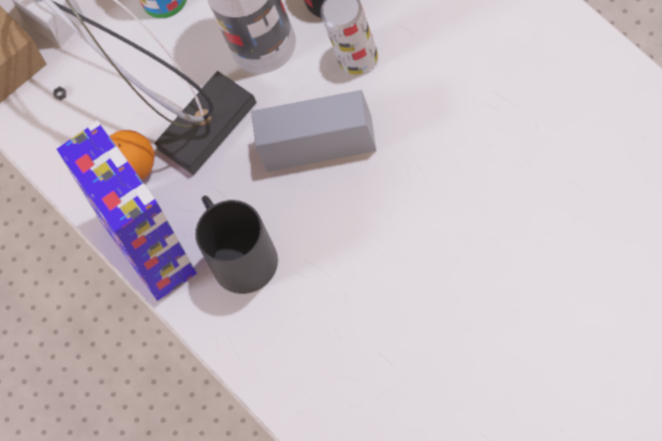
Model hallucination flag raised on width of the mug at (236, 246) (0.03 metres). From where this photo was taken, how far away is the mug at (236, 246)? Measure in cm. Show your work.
True size ~ 8.5 cm
Opposite edges: (204, 256), (264, 226)
Size in pixels = sqrt((264 - 204)**2 + (256 - 226)**2) = 67 px
Focal length ~ 2700 px
Distance = focal length * true size / size in pixels = 2700 * 8.5 / 67 = 342.5 cm
